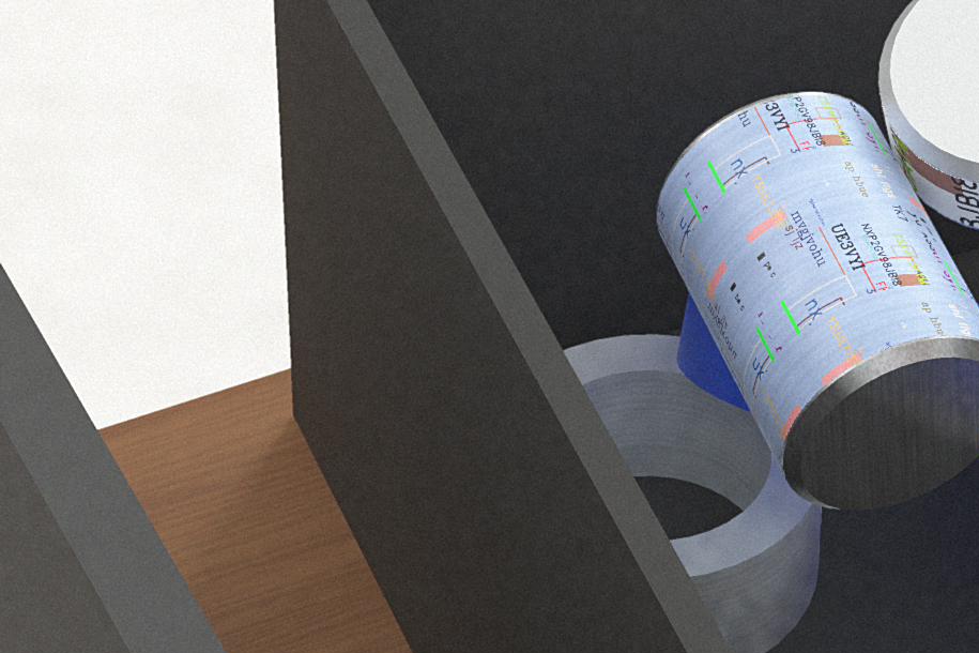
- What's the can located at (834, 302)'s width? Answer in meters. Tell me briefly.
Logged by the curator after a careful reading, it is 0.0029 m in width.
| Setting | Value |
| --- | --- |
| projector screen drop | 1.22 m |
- That 0.0029 m doesn't fit this picture. I'd estimate 0.07 m.
